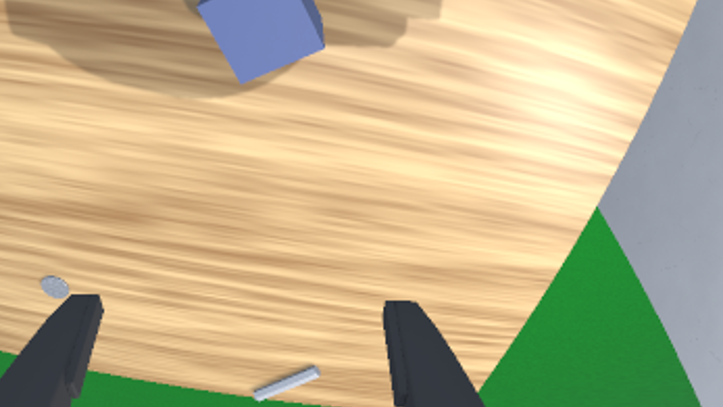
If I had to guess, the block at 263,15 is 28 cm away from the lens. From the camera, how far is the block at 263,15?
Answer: about 20.9 cm
